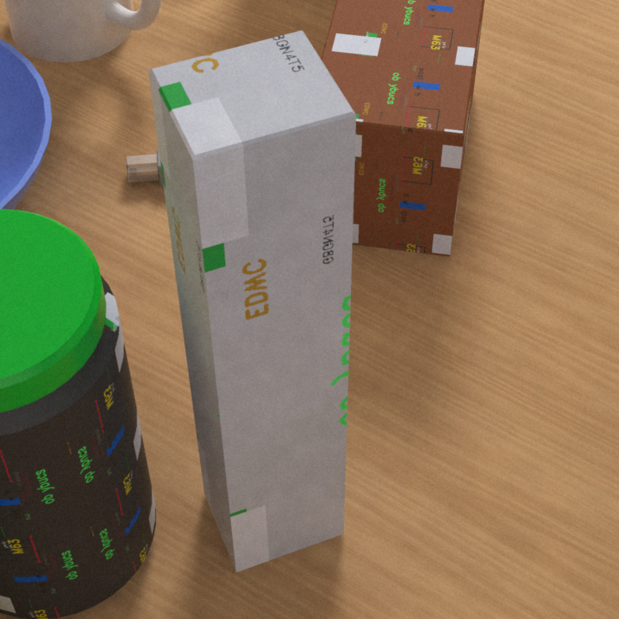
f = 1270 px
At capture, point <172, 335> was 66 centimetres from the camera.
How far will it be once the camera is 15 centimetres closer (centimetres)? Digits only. 51
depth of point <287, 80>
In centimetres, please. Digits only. 39.7
